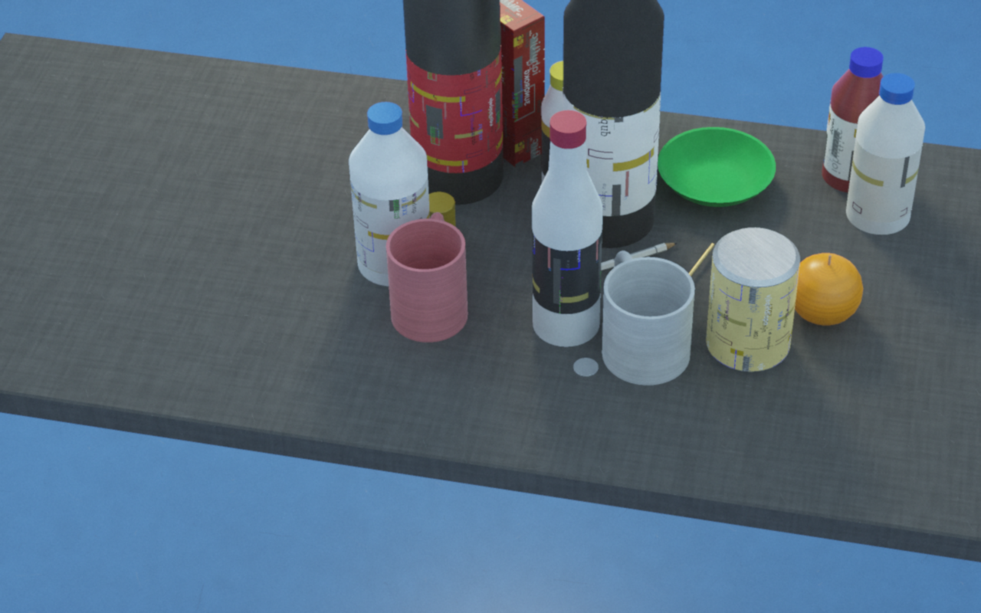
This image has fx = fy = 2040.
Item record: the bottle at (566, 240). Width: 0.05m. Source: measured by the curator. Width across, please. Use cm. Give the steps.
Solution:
True size ≈ 5.0 cm (your figure)
So the width is 5.0 cm.
